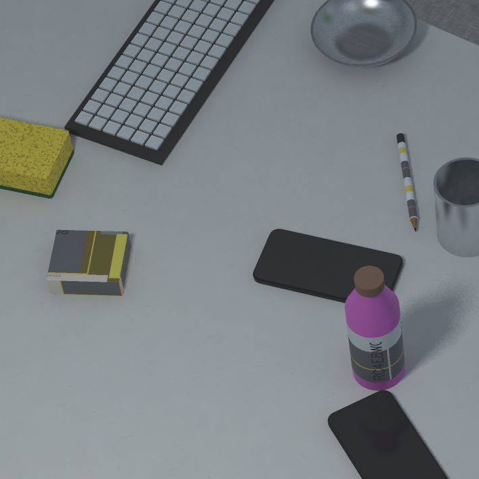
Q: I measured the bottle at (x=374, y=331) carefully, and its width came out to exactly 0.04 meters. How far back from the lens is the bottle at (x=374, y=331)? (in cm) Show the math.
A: Actual size = 4.0 cm (given)
Edges: (347, 330), (401, 325)
Apparent size = √((401 - 347)² + (330 - 325)²) = 54 px
Focal length ≈ 2310 px
Distance from the camera = focal length × actual size / apparent size = 2310 × 4.0 / 54 = 171.1 cm
